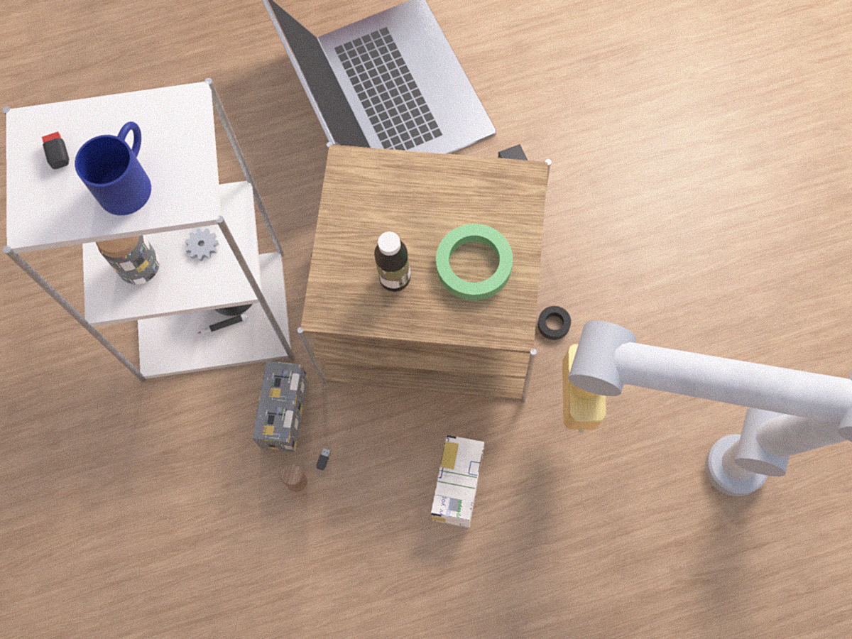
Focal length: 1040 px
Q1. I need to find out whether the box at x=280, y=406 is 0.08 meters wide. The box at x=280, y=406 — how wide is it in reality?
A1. 0.07 meters

